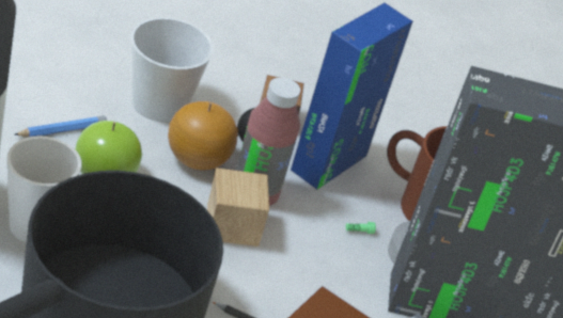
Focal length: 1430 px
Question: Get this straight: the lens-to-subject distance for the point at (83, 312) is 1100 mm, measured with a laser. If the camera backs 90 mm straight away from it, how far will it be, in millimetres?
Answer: 1190 mm

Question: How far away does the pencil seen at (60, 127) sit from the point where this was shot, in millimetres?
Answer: around 1352 mm

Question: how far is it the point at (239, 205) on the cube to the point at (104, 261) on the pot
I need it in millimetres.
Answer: around 128 mm

